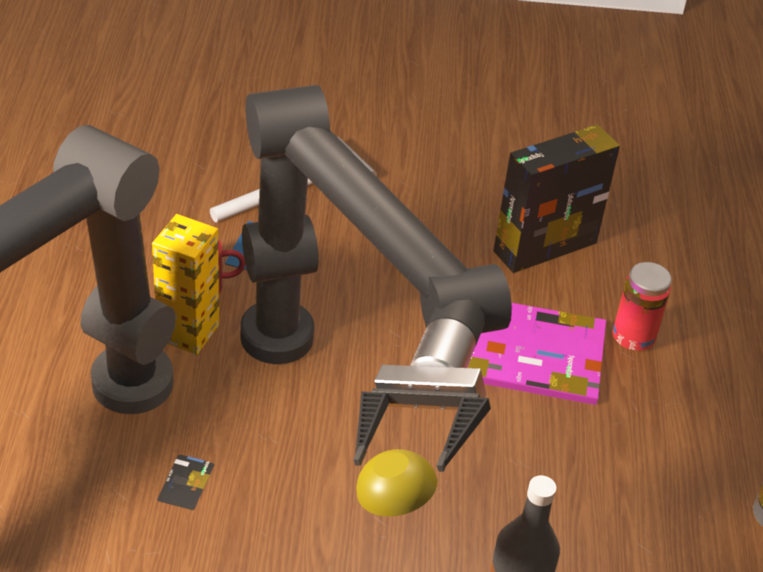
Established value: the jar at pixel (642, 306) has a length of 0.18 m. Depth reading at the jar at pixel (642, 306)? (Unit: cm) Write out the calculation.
True span ≈ 18.0 cm (your figure)
Edges: (630, 349), (654, 263)
Span in the image = √((654 - 630)² + (349 - 263)²) = 89 px
Focal length ≈ 1440 px
Distance = focal length · true span / span in the image = 1440 · 18.0 / 89 = 291.2 cm
